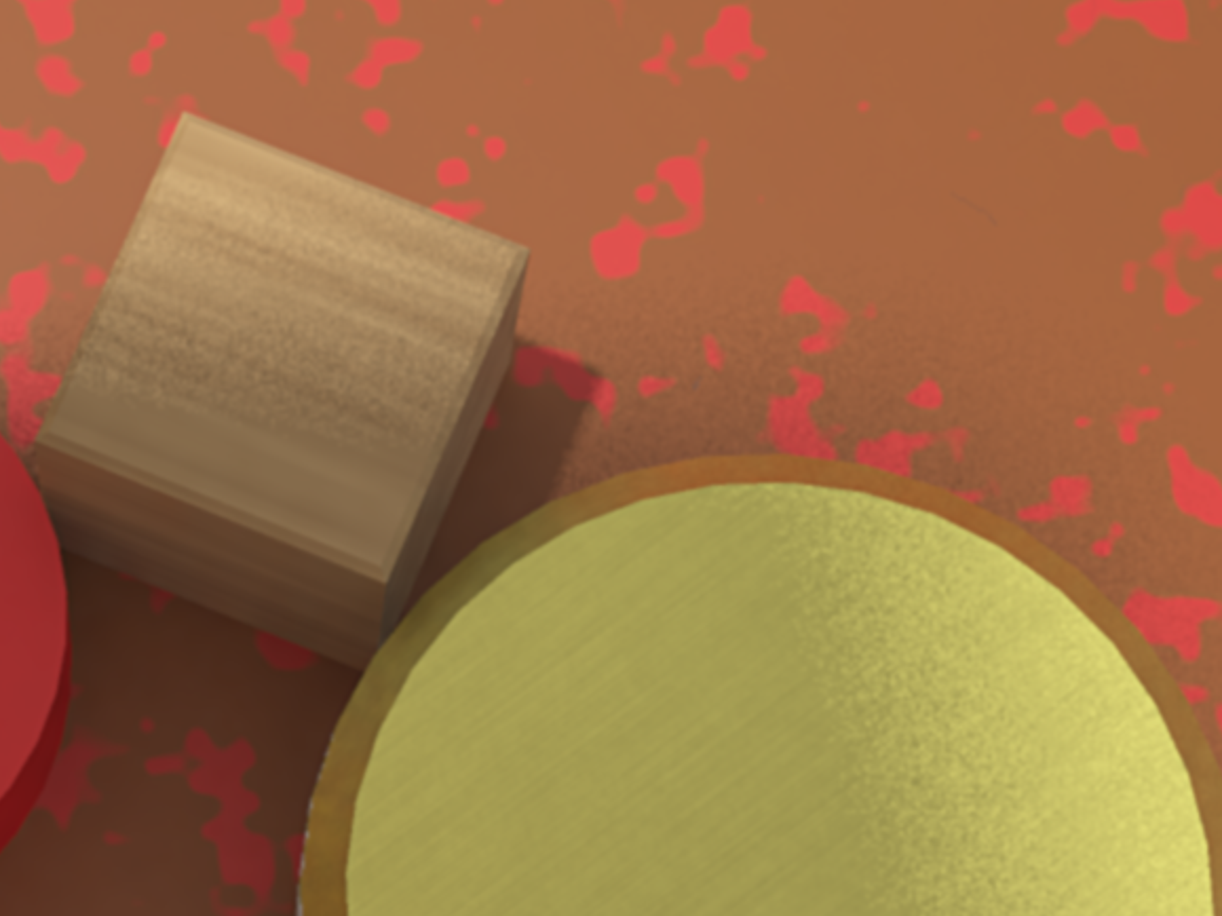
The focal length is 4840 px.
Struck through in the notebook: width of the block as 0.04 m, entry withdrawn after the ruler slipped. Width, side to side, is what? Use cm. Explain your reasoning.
Depth ≈ 45.0 cm
Opposite edges: (92, 315), (463, 467)
Apparent span = √((463 - 92)² + (467 - 315)²) = 401 px
Physical span = depth · apparent span / focal length = 45.0 · 401 / 4840 = 3.7 cm
